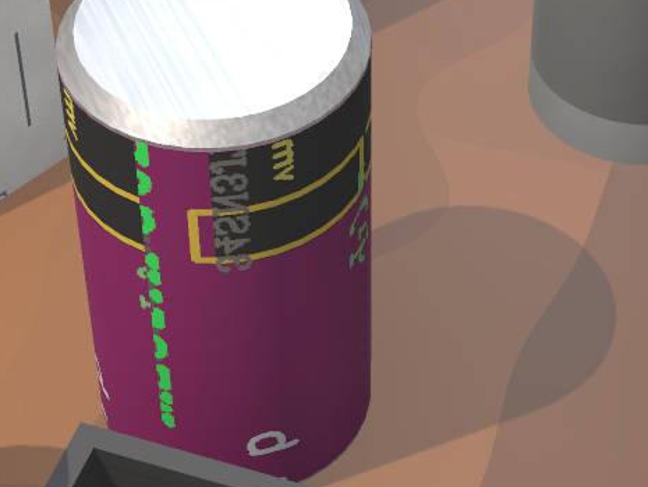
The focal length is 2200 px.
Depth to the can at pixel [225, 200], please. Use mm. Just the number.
446
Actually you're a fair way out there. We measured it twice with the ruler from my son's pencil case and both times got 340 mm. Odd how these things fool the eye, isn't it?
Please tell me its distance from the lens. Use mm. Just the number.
340
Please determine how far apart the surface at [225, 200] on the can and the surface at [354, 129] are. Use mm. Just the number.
24
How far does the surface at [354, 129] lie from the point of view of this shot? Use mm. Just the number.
347
